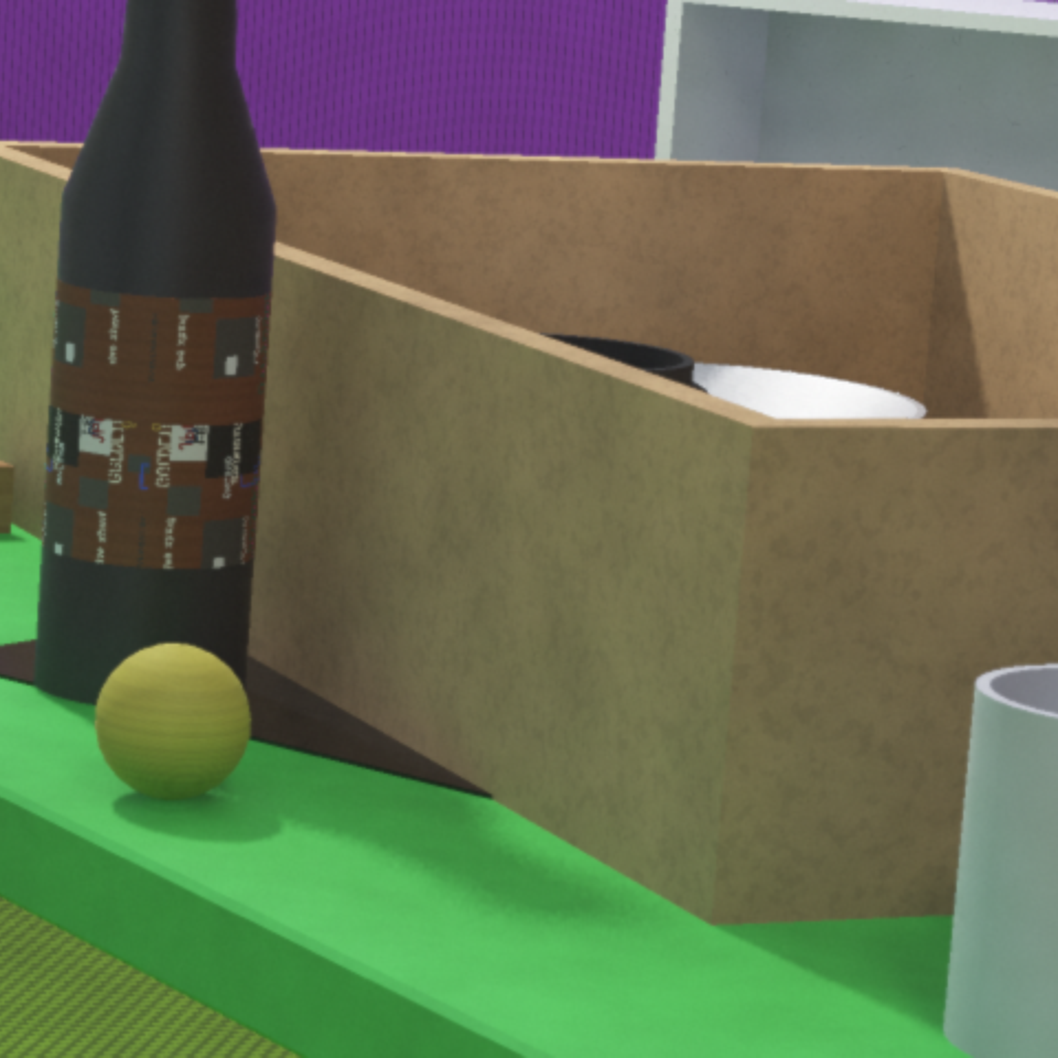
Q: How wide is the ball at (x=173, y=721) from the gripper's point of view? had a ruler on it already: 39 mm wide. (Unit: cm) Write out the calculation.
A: Actual size ≈ 3.9 cm (given)
There's nothing to calculate: the width is 3.9 cm.
